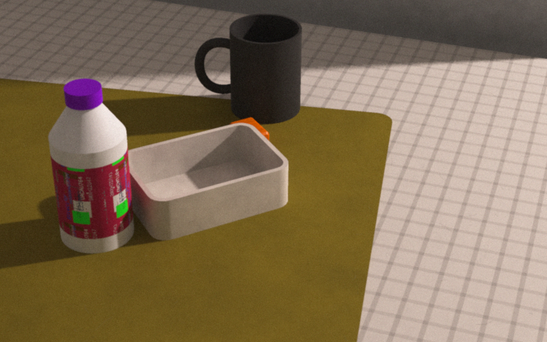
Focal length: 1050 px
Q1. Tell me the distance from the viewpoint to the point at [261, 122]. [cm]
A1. Approximately 108 cm.

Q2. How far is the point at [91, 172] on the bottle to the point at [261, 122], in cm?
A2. Approximately 27.2 cm.

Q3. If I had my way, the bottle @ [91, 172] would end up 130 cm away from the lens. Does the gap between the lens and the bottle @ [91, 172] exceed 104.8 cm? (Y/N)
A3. N.

